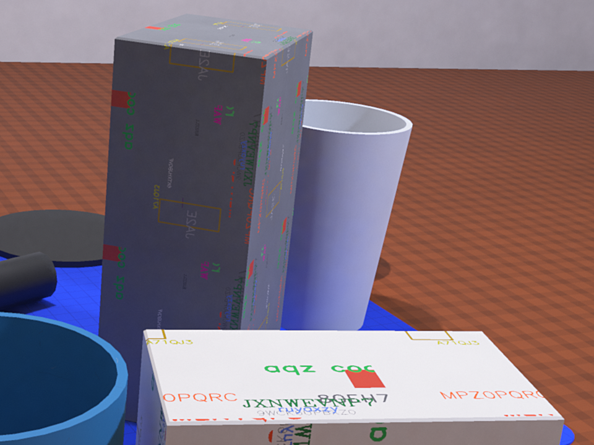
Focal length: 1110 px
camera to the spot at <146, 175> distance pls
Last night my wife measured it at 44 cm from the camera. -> The depth is 44 cm.
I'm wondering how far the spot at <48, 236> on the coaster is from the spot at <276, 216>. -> Straight line: 23.5 cm.
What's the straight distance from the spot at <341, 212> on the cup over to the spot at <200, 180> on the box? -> 13.5 cm
